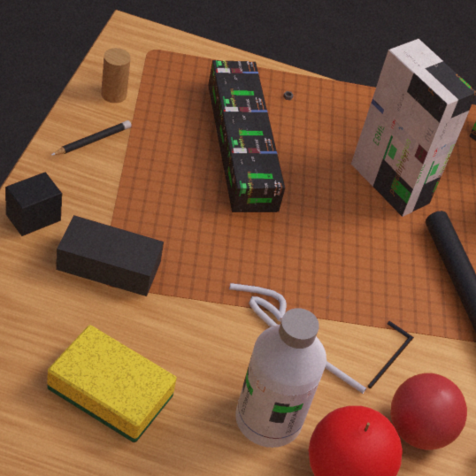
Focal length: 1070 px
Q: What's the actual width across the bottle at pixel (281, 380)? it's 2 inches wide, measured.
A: 2 inches
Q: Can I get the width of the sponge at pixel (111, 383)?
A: 2 inches
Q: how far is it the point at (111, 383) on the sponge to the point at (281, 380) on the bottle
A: 5 inches
